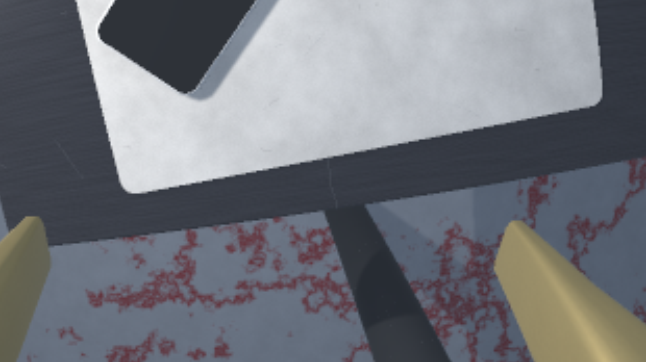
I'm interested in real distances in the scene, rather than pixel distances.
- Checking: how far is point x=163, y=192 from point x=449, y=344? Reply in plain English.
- Close to 134 cm.
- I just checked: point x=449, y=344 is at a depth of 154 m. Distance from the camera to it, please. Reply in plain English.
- It looks closer to 154 cm, so I'd double-check that 154 m.
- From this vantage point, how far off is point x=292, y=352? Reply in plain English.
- Somewhere near 149 cm.
